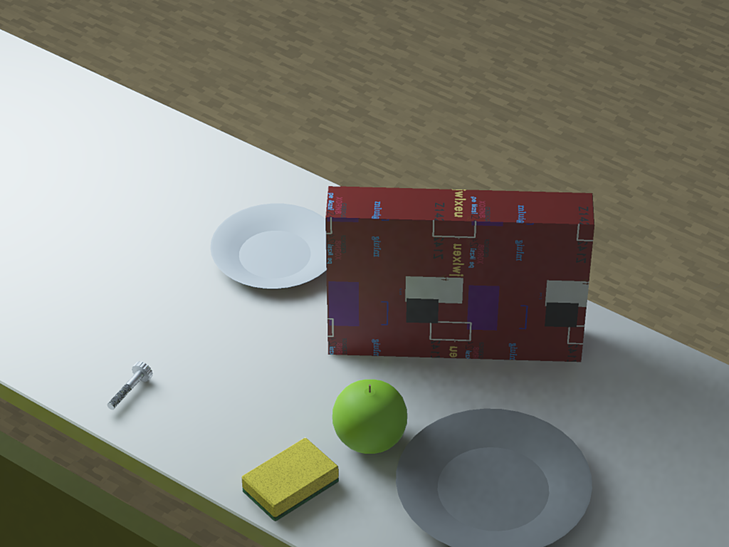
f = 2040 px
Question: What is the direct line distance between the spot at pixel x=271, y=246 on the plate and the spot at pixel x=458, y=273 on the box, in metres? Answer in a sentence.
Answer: The distance is about 0.31 m.

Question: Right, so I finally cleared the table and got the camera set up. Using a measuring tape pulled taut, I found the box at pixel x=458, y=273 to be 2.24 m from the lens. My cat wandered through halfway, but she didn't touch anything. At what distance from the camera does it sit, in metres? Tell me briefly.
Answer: According to the information above, 2.24 m.

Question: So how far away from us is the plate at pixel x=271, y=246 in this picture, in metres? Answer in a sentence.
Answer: The depth is 2.47 m.

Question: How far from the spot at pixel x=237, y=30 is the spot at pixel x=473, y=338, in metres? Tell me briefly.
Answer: Straight line: 1.96 m.

